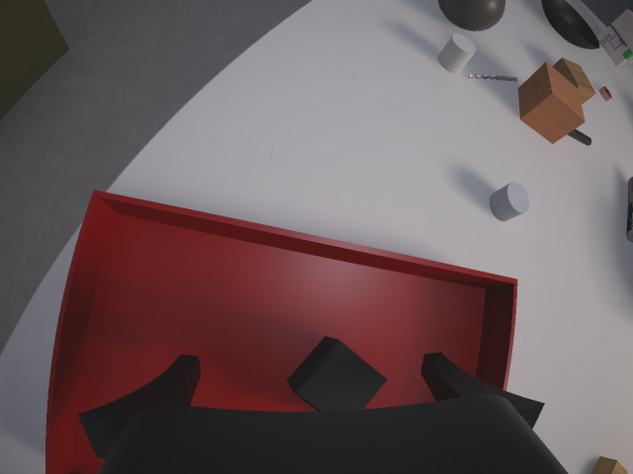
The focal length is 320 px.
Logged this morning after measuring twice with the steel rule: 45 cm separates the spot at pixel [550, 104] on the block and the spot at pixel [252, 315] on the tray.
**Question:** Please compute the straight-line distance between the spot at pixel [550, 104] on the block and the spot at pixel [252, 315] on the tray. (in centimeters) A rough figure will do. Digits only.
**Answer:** 45

